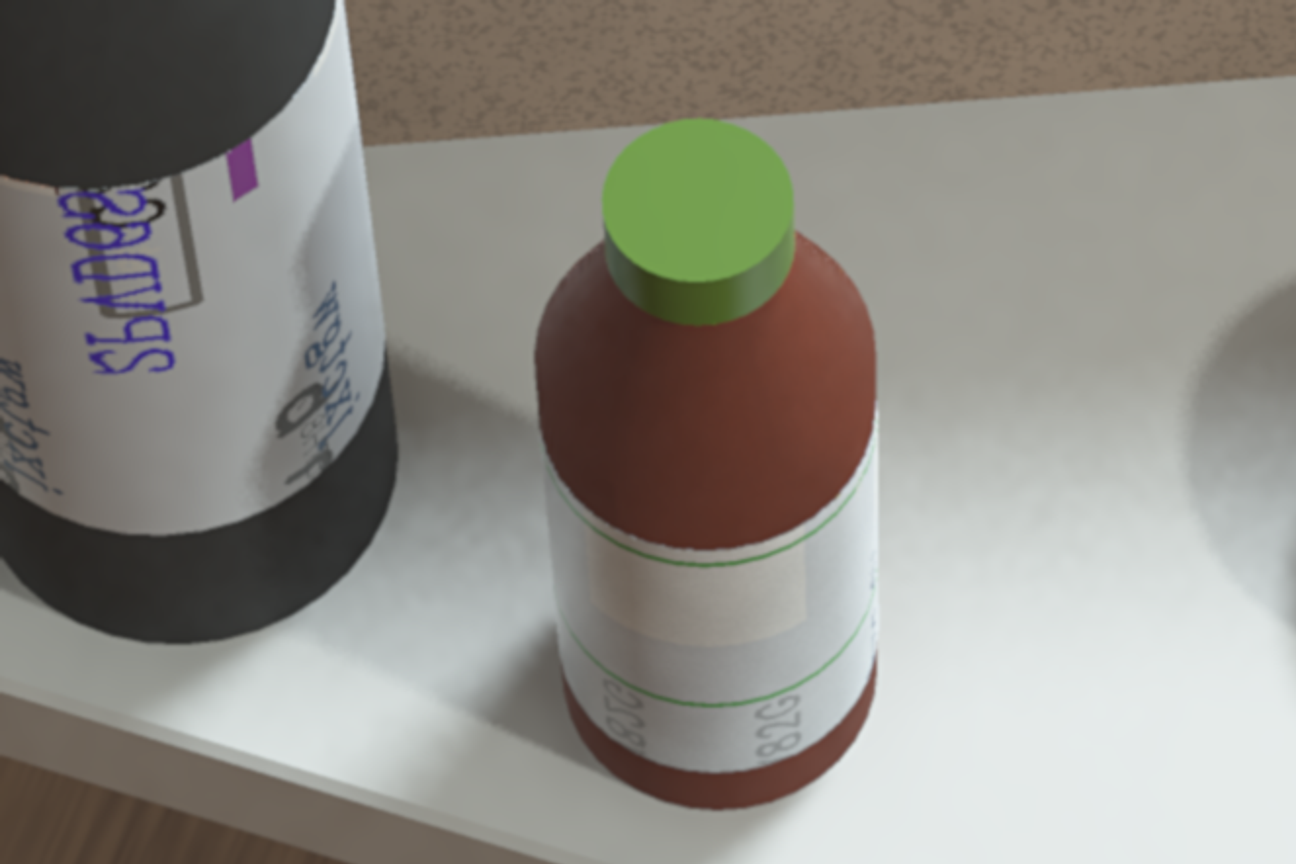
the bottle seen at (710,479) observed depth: 1.055 meters
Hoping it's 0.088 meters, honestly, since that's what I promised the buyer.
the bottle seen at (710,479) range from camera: 1.055 meters
